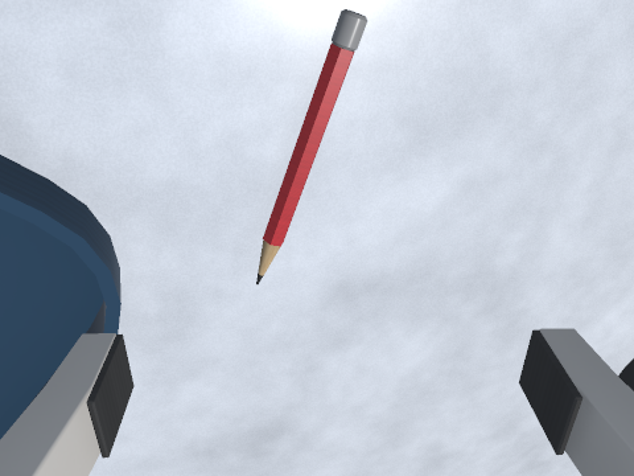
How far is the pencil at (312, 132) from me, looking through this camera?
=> 188 millimeters
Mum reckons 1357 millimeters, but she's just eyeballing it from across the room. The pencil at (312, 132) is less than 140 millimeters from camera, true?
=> no
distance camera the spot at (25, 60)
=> 153 millimeters
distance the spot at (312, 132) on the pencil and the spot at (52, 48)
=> 87 millimeters
